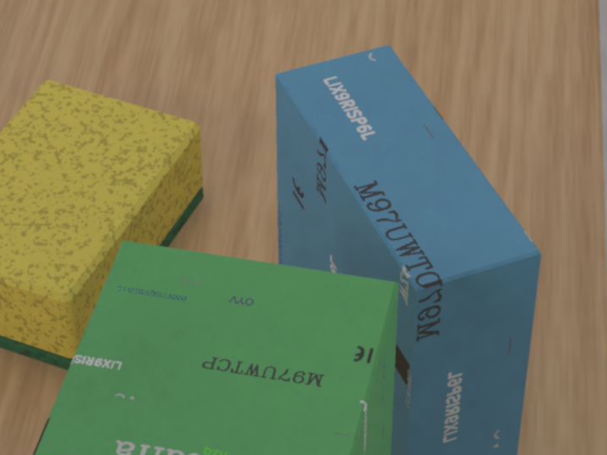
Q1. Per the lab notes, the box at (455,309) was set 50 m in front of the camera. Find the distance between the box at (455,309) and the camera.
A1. I think there's been a mix-up: it looks like 50.5 cm, not 50 m.

